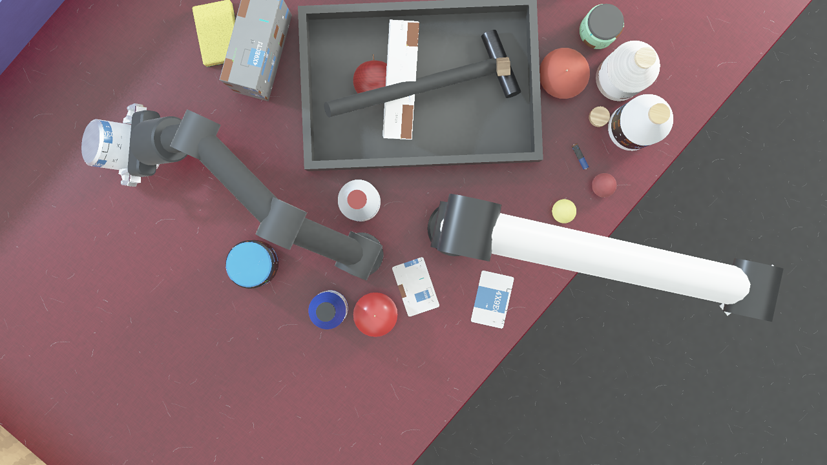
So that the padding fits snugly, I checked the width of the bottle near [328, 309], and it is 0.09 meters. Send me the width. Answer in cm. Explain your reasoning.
Actual span = 9.0 cm (from the question)
No estimate is needed, so the answer is 9.0 cm.
